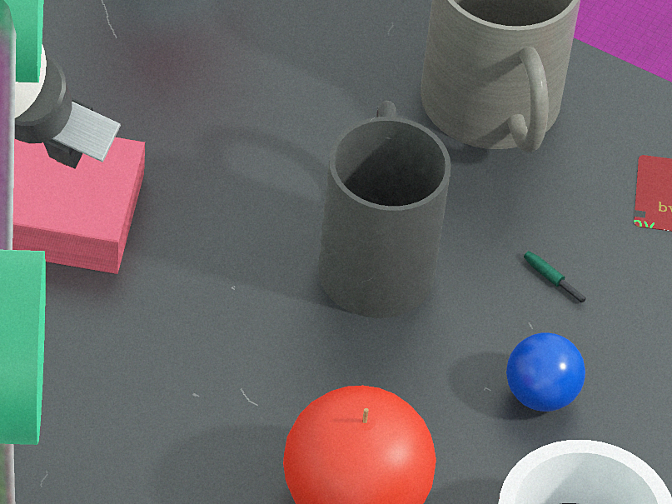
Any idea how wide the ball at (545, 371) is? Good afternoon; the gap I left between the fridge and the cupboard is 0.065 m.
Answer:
0.04 m.
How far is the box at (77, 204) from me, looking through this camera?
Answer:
1.76 m.
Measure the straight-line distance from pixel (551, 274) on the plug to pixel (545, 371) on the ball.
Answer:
0.1 m.
